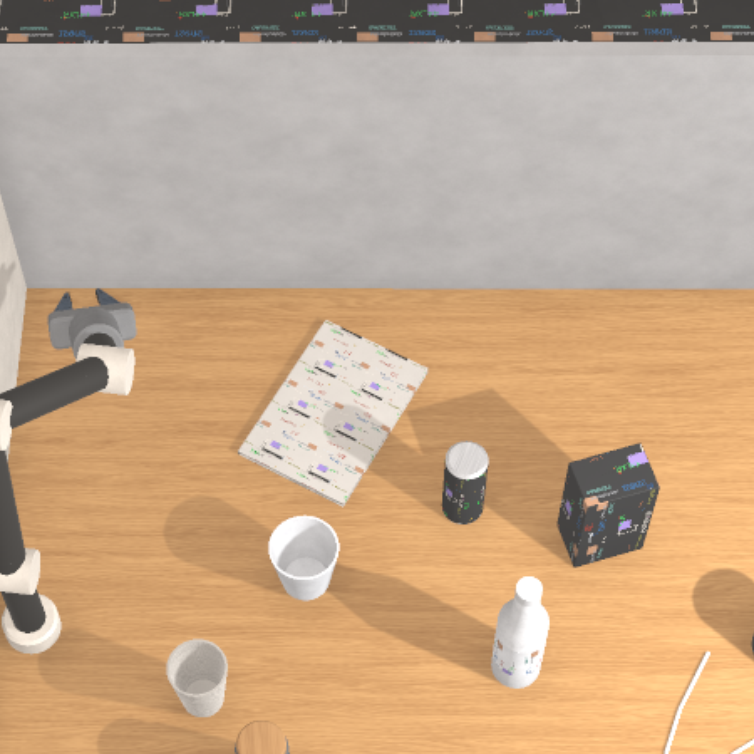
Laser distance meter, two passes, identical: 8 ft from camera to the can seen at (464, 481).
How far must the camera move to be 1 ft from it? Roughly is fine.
Going by the figure you gave, it's 7 ft.

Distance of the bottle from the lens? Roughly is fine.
8 ft.

